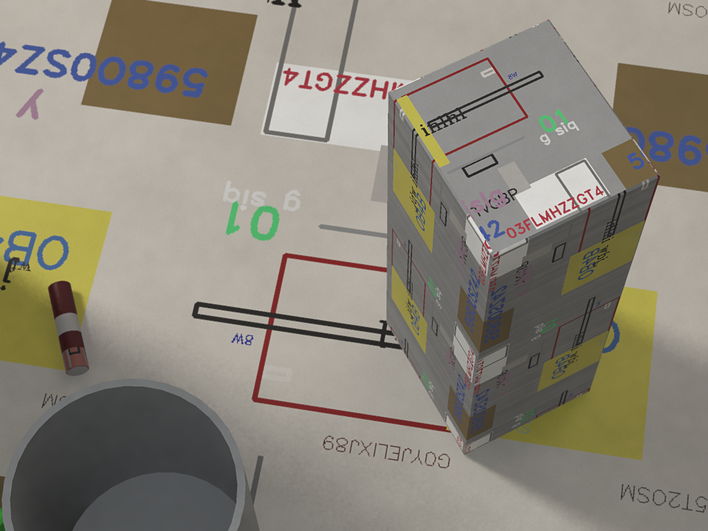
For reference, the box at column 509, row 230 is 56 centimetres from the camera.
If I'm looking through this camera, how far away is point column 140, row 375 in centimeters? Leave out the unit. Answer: 77.2
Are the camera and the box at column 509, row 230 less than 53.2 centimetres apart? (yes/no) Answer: no
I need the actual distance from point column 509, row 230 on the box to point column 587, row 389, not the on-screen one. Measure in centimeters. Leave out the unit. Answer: 22.1
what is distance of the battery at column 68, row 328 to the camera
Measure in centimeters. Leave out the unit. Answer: 77.1
